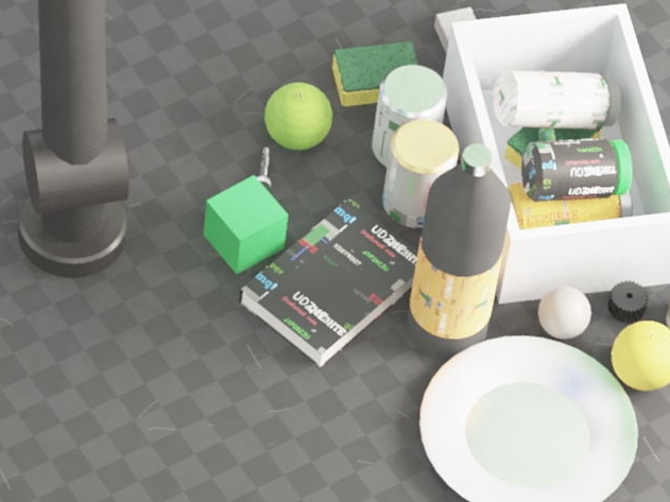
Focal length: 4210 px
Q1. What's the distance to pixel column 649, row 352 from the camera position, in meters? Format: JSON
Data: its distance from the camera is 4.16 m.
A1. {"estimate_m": 4.16}

